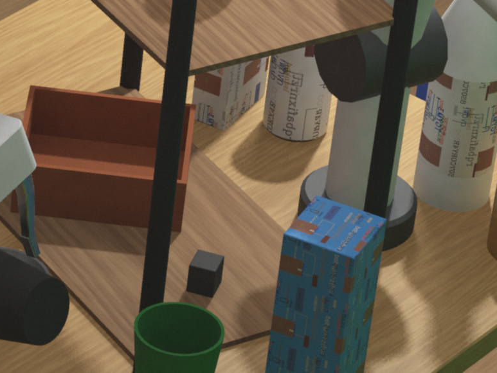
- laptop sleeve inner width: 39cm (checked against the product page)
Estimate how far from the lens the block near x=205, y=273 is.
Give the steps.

True span ≈ 3.1 cm
Opposite edges: (188, 269), (221, 277)
Apparent span = √((221 − 188)² + (277 − 269)²) = 34 px
Focal length ≈ 3470 px
Depth = focal length × true span / apparent span = 3470 × 3.1 / 34 = 316.4 cm
